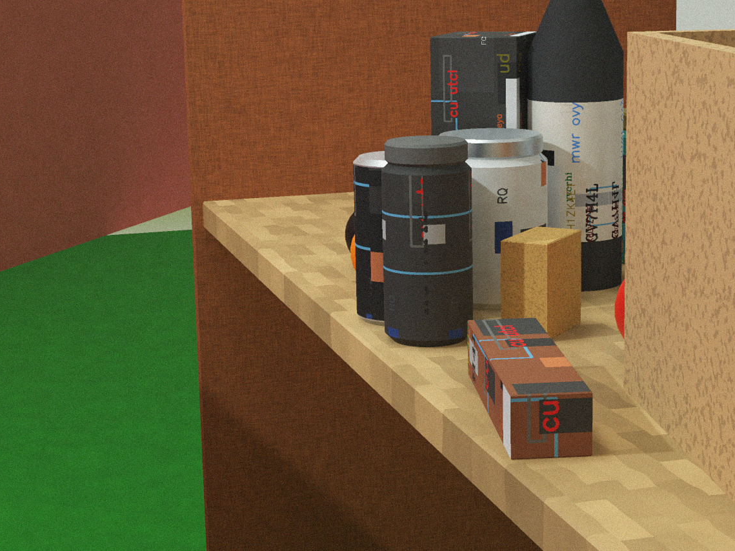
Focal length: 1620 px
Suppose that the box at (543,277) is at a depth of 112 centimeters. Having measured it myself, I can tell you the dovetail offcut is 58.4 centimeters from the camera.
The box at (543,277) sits 112 centimeters from the camera.
